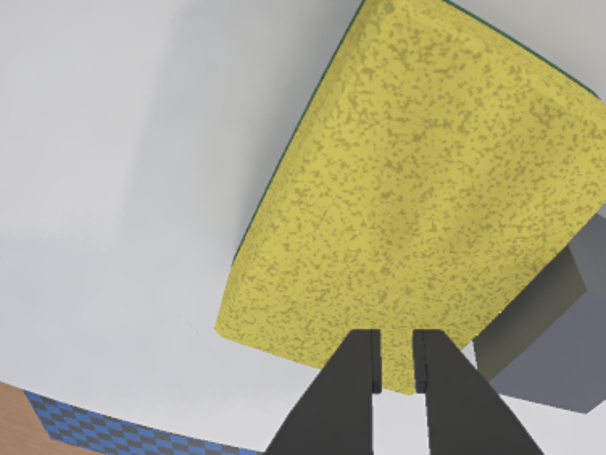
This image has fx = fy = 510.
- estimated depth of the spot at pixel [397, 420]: 23.5 centimeters
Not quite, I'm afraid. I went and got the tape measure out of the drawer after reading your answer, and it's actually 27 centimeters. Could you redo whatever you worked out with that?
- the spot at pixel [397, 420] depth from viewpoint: 27 centimeters
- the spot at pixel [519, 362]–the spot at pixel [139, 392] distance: 21.6 centimeters
